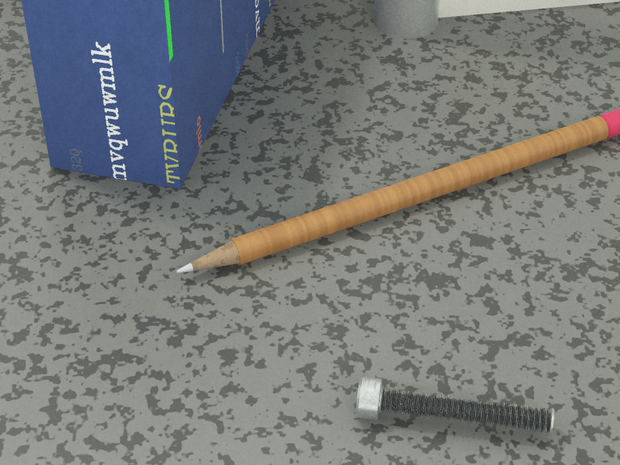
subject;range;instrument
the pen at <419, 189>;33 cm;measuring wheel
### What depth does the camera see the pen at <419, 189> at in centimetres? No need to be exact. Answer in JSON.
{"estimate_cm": 33}

